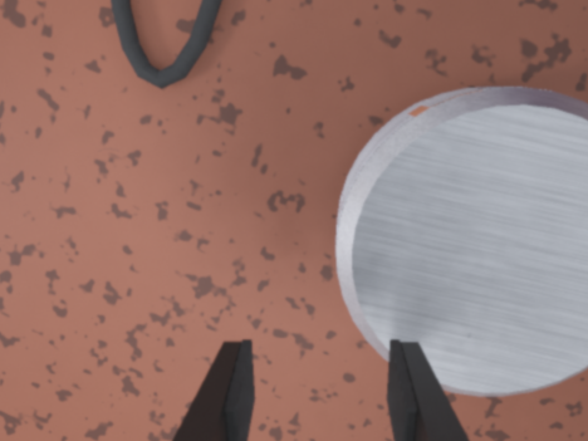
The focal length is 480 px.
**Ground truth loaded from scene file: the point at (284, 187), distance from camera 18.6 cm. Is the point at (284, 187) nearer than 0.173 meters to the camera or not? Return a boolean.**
False

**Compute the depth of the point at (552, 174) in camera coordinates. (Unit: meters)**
0.134

